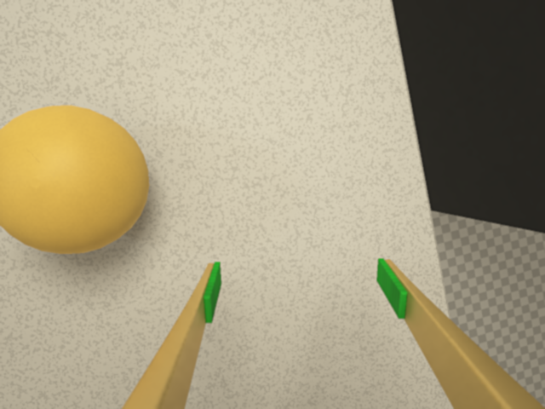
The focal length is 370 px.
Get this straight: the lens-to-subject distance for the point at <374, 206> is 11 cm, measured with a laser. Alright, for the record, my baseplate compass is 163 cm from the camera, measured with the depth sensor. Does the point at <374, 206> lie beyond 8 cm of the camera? Yes.
